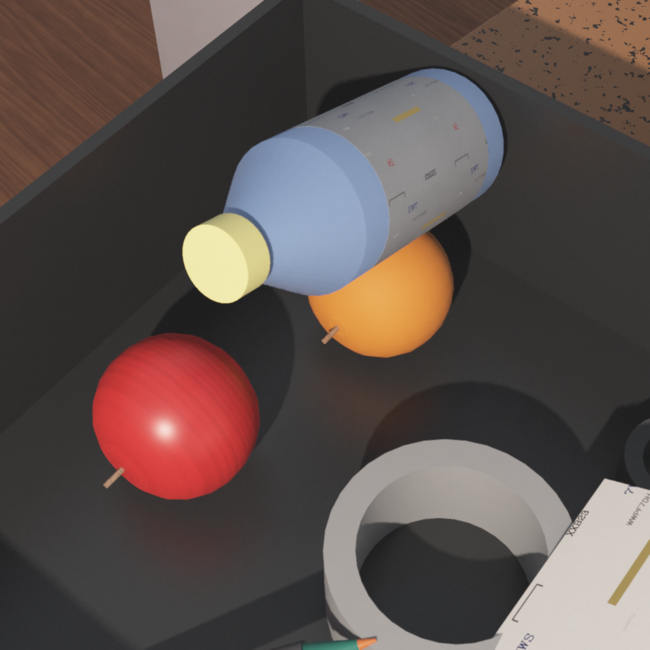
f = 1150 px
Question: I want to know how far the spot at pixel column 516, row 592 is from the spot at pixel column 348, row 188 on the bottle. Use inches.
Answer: 7.6 inches

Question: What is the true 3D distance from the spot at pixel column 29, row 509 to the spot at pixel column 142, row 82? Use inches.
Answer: 62.6 inches

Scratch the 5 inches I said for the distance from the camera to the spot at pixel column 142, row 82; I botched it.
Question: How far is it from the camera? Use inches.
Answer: 79.3 inches

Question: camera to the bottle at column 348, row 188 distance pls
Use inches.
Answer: 16.8 inches

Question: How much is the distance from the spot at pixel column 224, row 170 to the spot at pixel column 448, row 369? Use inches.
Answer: 6 inches

